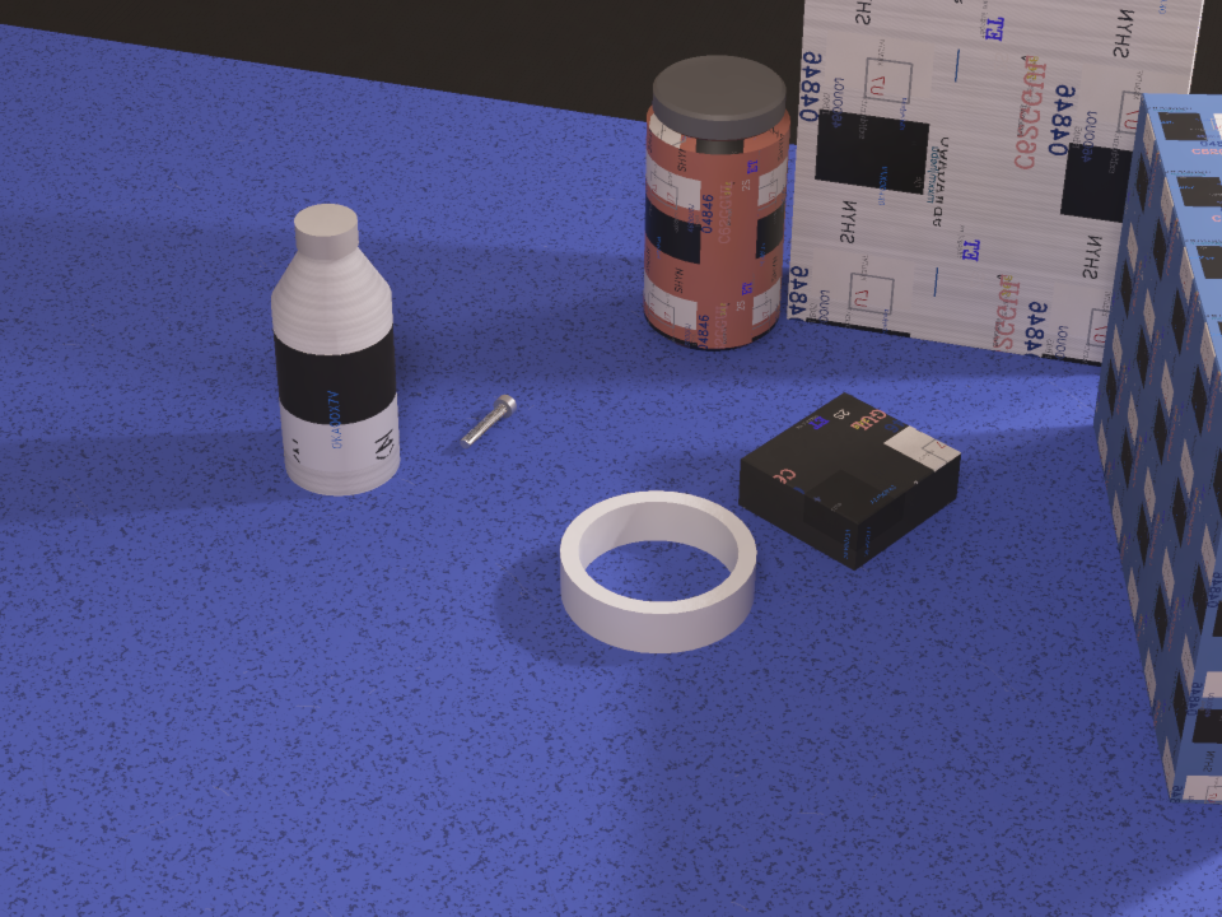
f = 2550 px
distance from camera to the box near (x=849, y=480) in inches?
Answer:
about 49 inches
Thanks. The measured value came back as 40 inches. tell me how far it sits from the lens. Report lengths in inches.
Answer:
40 inches
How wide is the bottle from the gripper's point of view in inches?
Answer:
about 2 inches
